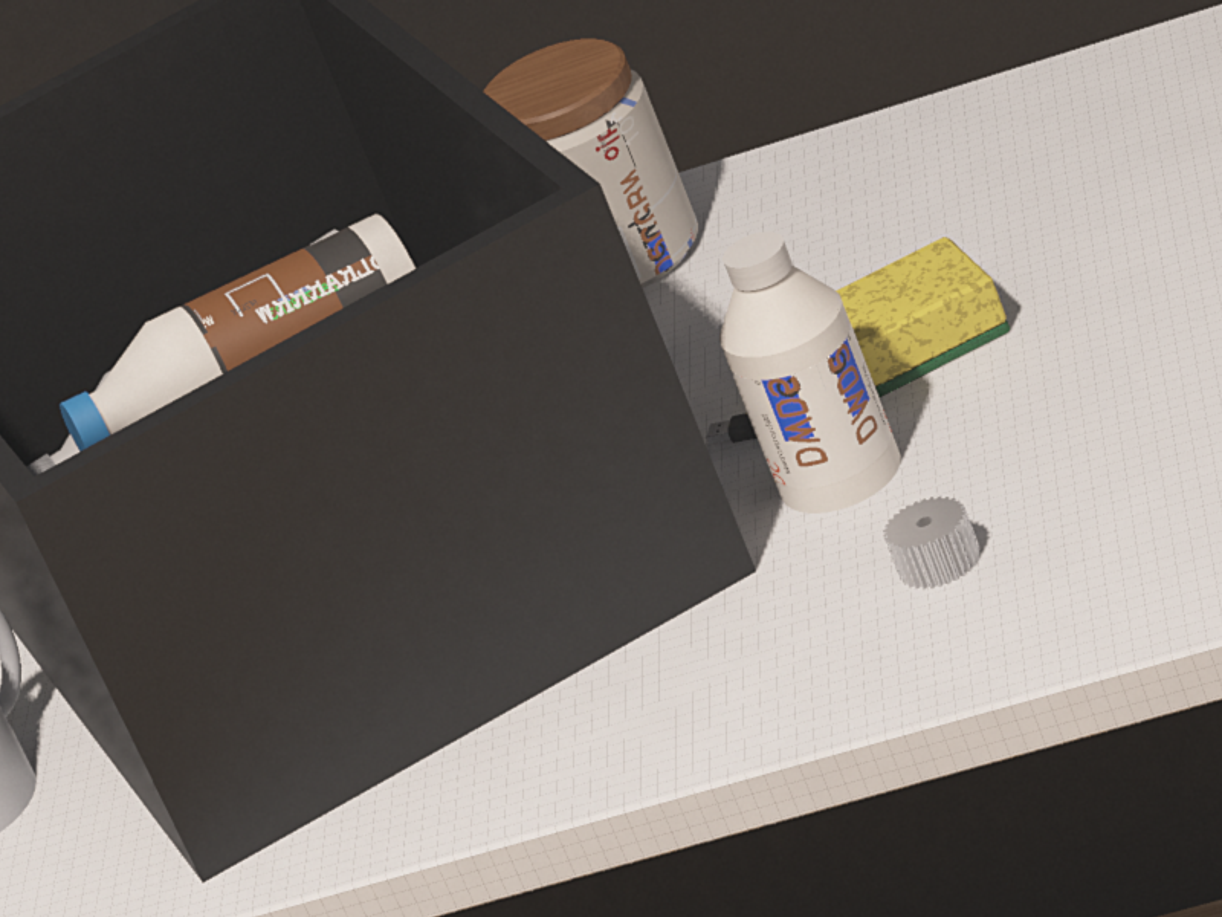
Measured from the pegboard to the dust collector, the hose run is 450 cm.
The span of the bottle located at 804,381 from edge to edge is 6 cm.
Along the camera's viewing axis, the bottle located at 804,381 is 231 cm out.
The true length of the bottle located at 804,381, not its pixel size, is 14 cm.
